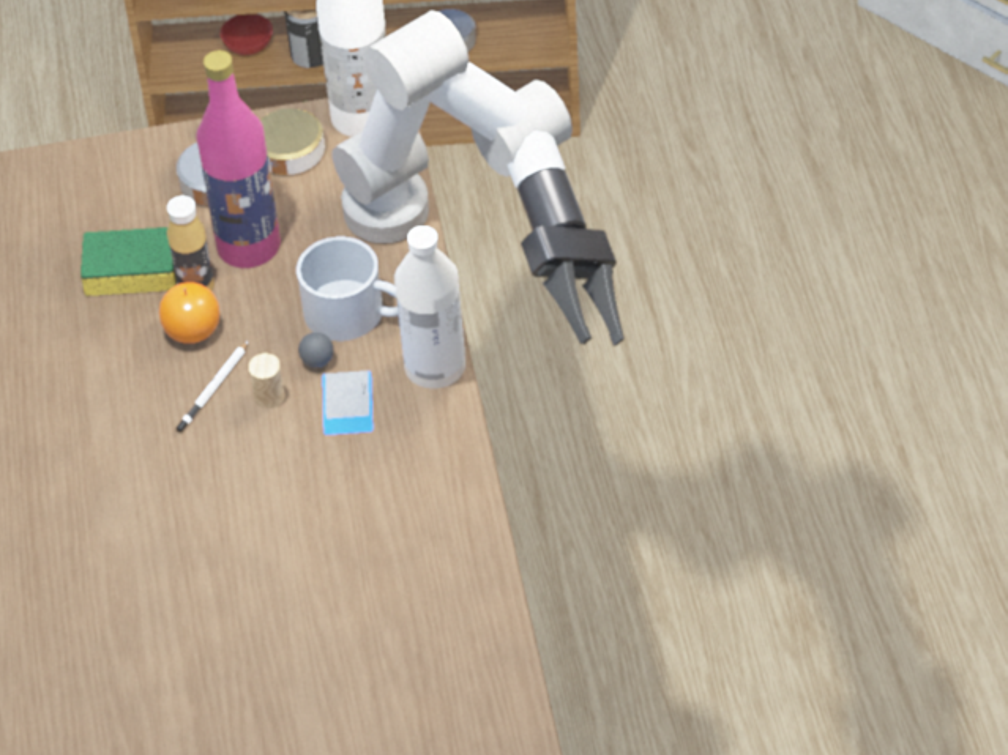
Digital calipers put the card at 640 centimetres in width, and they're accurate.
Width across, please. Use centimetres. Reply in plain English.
That 640 centimetres doesn't fit this picture. I'd estimate 5 centimetres.

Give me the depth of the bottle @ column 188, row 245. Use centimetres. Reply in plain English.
About 320 centimetres.

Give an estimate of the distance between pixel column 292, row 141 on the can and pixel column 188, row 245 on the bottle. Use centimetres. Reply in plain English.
About 24 centimetres, straight-line.

